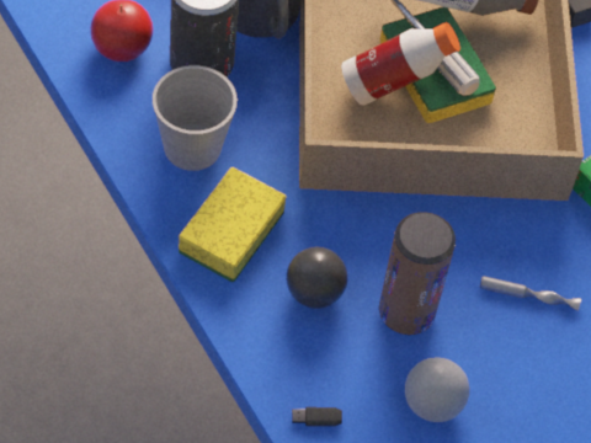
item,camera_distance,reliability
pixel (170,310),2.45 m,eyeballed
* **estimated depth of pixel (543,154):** 1.7 m
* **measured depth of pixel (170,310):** 2.63 m
